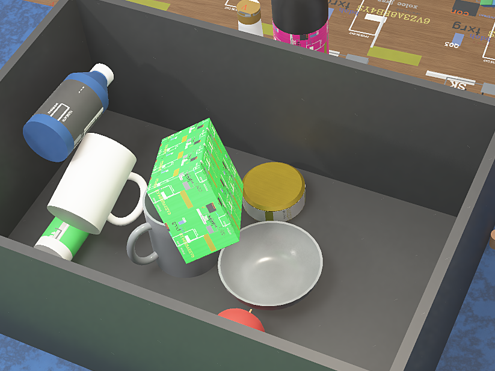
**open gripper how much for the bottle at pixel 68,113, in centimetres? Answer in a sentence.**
That'd be about 6.3cm.

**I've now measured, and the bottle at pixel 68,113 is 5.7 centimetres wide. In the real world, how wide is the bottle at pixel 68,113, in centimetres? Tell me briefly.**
5.7cm wide.

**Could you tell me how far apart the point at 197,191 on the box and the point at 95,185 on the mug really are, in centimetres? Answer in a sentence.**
It comes to 21.3cm.

